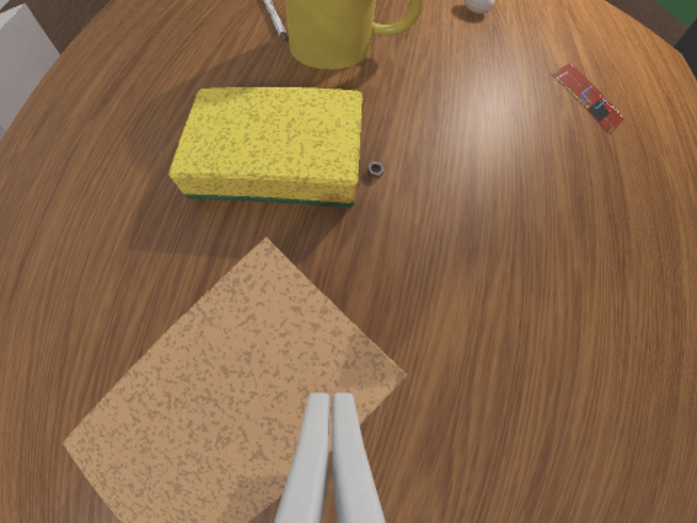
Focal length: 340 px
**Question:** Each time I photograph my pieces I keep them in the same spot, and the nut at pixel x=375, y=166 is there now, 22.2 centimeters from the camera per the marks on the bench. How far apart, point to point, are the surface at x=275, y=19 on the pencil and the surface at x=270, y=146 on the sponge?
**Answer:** About 17.7 centimeters

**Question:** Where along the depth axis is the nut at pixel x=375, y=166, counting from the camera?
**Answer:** 22.2 centimeters

